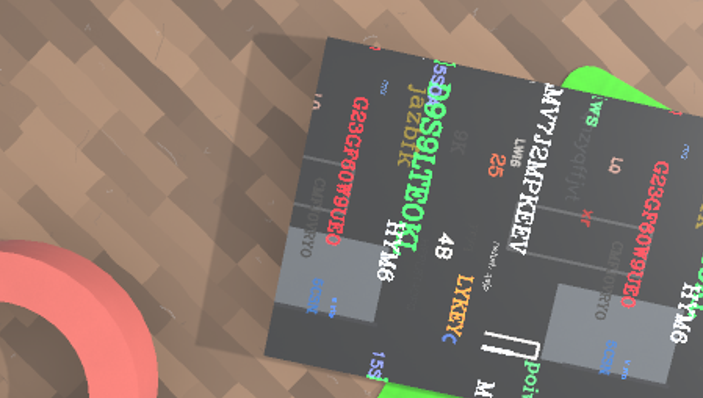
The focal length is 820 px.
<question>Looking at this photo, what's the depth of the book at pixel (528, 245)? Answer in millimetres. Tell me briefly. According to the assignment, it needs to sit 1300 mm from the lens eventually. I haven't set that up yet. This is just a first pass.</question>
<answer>Estimated at 315 mm.</answer>
